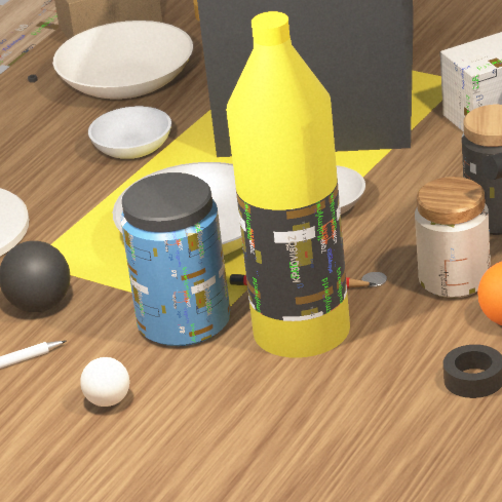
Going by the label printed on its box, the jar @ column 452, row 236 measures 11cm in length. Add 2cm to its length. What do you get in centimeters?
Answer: 13cm
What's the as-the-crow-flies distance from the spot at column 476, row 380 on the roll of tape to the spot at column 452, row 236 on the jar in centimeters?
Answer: 16cm
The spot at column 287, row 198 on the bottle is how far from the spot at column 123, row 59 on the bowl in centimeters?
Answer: 65cm
